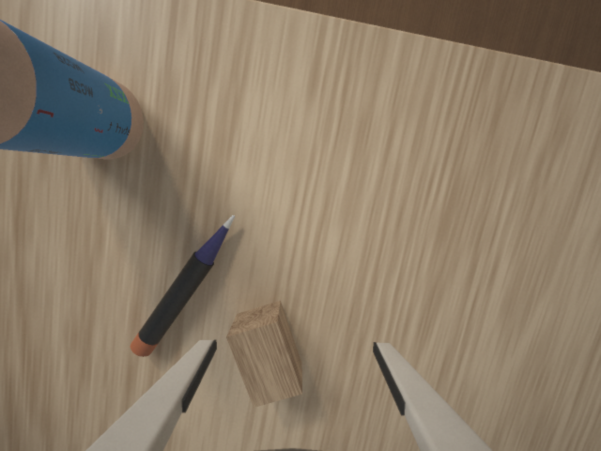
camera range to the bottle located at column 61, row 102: 136 millimeters
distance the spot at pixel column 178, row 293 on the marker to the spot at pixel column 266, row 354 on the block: 76 millimeters
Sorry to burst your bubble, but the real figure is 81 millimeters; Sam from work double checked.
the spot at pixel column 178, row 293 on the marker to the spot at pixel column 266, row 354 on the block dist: 81 millimeters
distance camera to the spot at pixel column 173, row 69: 216 millimeters
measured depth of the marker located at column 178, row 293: 224 millimeters
